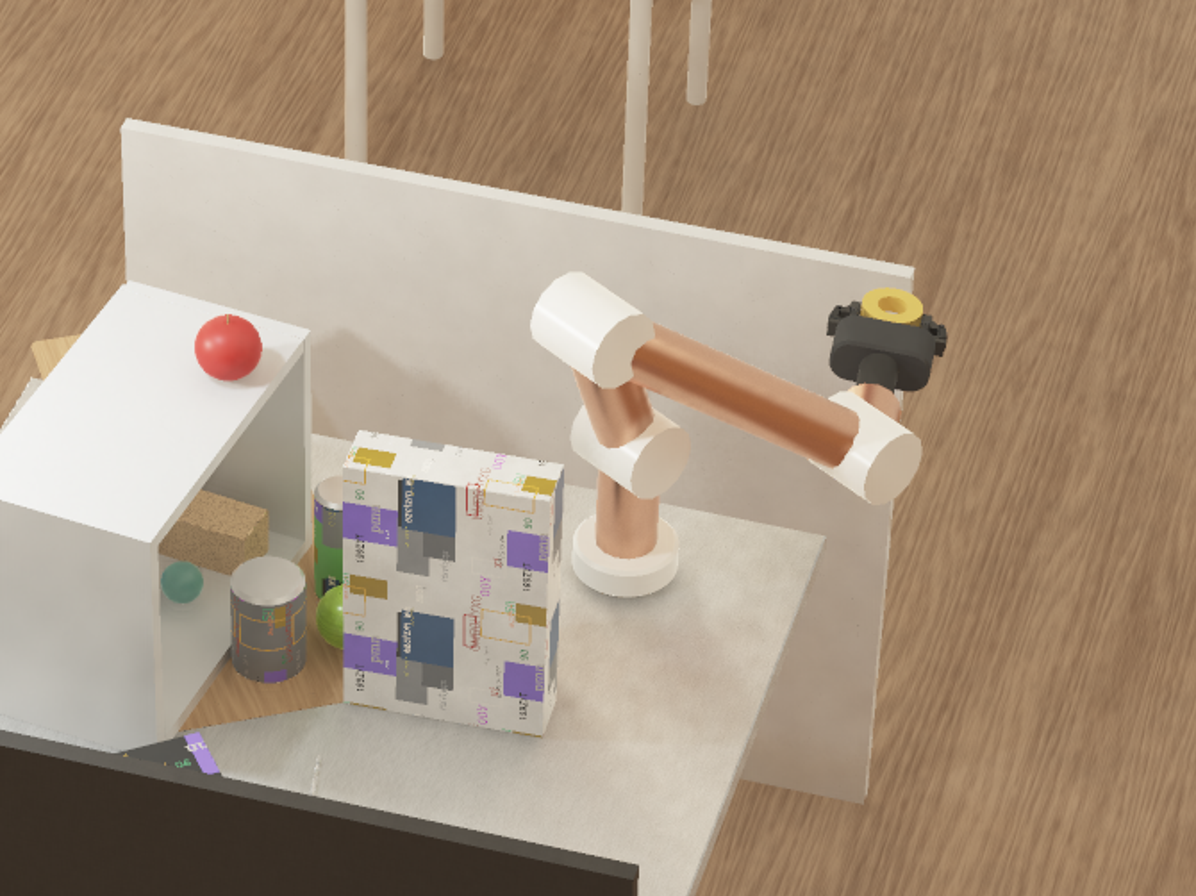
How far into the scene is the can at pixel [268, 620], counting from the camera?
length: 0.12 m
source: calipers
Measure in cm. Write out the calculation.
Actual size = 12.0 cm (your figure)
Edges: (268, 557), (268, 682)
Size in the image = 682 - 557 = 125 px
Focal length ~ 4940 px
Distance from the camera = focal length * actual size / size in the image = 4940 * 12.0 / 125 = 474.2 cm
